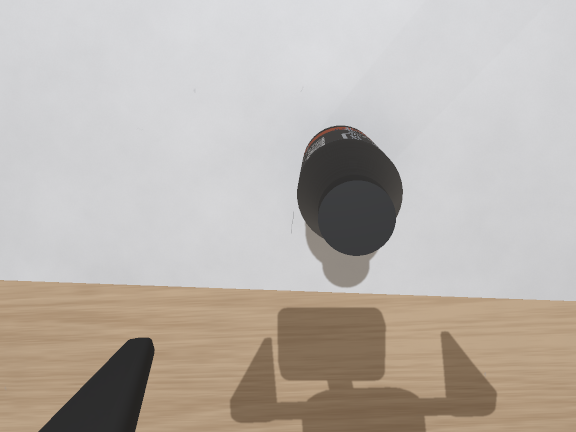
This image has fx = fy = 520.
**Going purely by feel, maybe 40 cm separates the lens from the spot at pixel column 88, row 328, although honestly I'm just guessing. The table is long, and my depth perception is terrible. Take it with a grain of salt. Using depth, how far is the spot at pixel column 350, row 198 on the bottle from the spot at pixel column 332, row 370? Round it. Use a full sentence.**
The Euclidean distance from the spot at pixel column 350, row 198 on the bottle to the spot at pixel column 332, row 370 measures 22 cm.

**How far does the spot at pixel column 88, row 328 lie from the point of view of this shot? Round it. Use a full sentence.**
The camera is separated from the spot at pixel column 88, row 328 by 39 cm.

